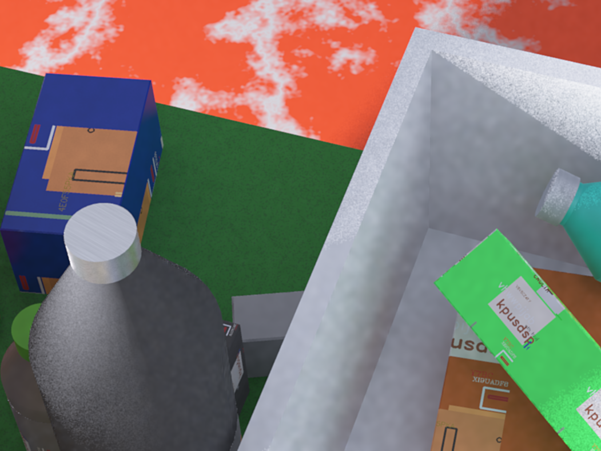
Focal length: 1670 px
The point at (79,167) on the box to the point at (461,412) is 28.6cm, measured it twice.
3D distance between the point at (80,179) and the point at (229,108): 101cm.
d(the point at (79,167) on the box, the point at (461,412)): 28.6cm.
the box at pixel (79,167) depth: 102.2cm.
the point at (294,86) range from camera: 203.5cm.
